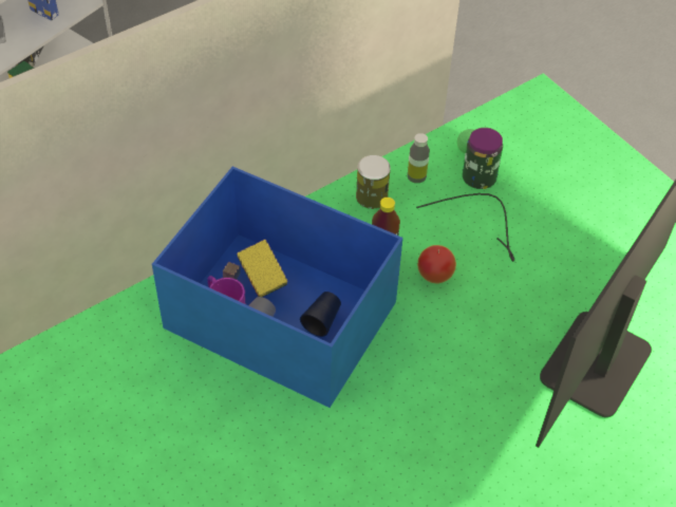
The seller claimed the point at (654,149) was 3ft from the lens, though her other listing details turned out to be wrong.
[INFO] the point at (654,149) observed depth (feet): 12
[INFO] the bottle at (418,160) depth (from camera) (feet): 8
